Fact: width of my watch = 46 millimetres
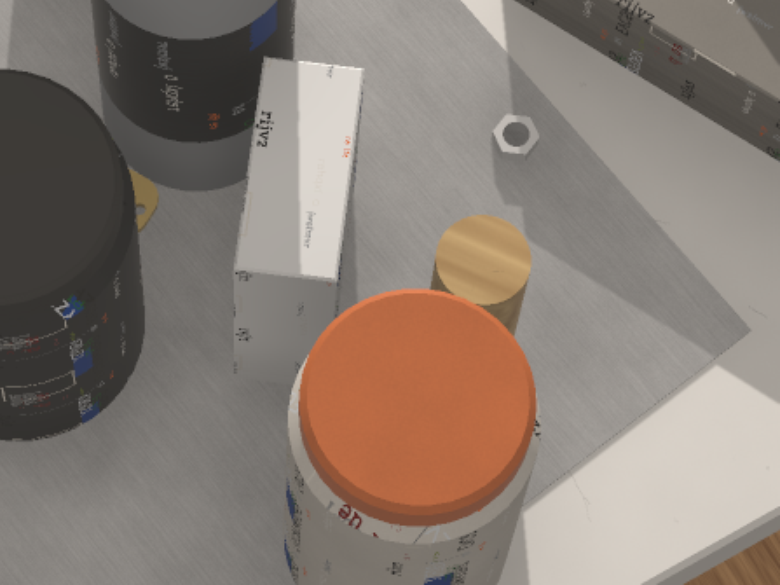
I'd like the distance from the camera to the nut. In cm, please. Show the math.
Real size ~ 1.4 cm
Endpoints: (492, 135), (537, 140)
Size in pixels = sqrt((537 - 492)**2 + (140 - 135)**2) = 45 px
Focal length ~ 3160 px
Depth = focal length * real size / size in pixels = 3160 * 1.4 / 45 = 98.3 cm
